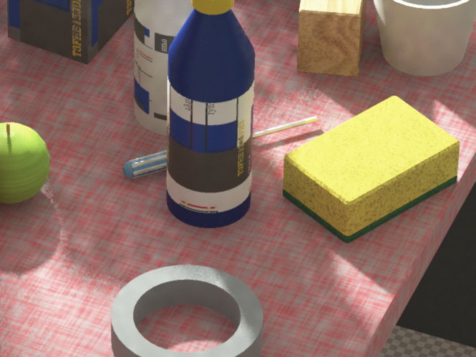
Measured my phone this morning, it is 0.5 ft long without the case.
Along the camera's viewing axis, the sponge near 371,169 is 9.1 ft out.
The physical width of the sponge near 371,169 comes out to 0.3 ft.
